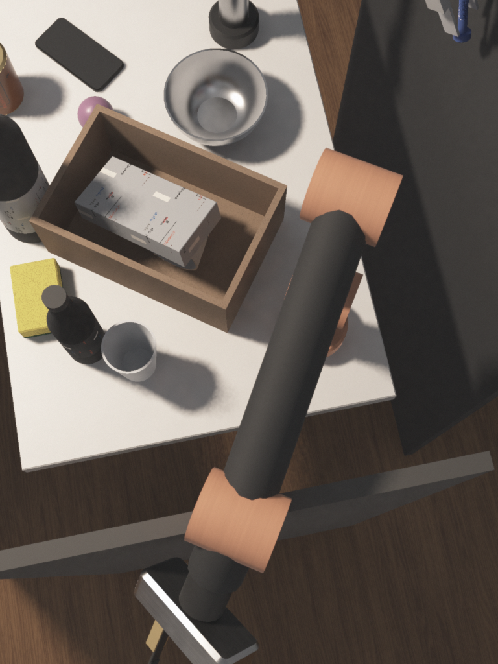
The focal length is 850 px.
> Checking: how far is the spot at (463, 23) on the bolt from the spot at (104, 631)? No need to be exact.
Roughly 154 centimeters
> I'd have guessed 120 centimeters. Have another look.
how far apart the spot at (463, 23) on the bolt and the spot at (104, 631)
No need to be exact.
Roughly 154 centimeters
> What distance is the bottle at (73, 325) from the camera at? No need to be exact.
Roughly 109 centimeters
